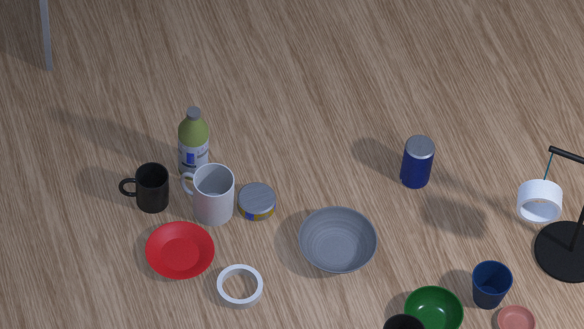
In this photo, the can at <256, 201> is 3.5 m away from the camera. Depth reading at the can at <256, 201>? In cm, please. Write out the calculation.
Depth = 350.0 cm (from the question)
Answer: 350.0 cm
